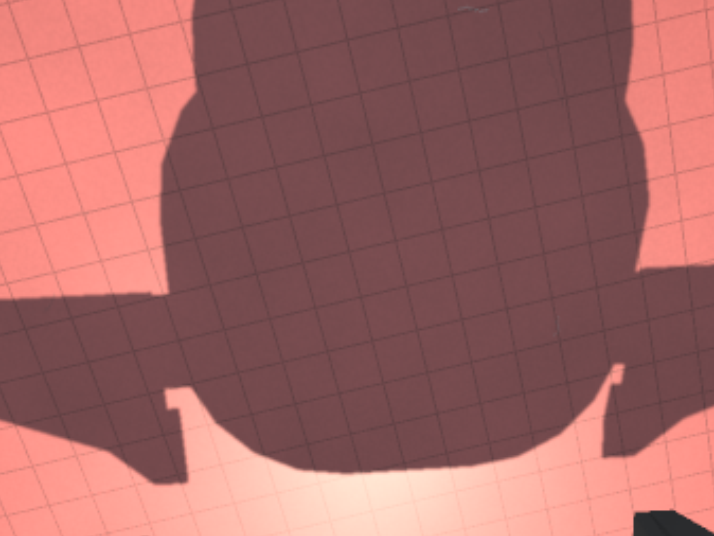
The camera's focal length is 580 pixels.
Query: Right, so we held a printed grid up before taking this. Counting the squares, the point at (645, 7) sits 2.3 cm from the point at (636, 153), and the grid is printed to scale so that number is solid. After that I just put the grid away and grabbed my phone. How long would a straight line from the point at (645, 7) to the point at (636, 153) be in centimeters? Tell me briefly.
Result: Straight line: 2.3 cm.
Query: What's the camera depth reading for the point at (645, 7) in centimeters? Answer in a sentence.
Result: That's 9.3 cm.
